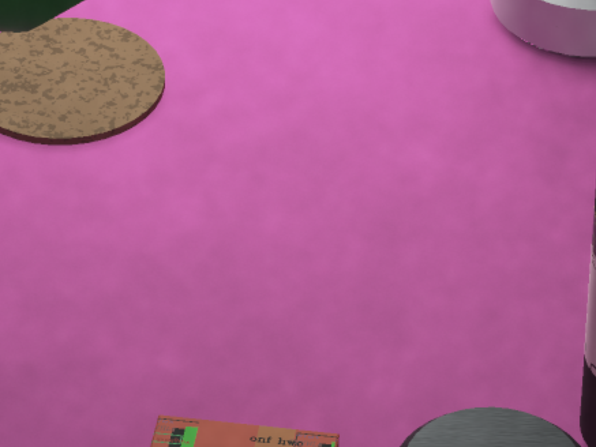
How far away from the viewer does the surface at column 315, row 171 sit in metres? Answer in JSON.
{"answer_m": 1.67}
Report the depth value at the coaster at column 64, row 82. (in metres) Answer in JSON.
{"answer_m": 1.72}
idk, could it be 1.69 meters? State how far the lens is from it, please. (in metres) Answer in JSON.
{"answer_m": 1.72}
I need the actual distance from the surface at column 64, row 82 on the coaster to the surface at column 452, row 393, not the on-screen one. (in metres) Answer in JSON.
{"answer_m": 0.27}
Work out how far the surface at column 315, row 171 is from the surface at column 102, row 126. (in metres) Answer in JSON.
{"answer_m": 0.1}
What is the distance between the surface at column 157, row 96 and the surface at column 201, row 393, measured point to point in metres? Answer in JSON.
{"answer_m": 0.2}
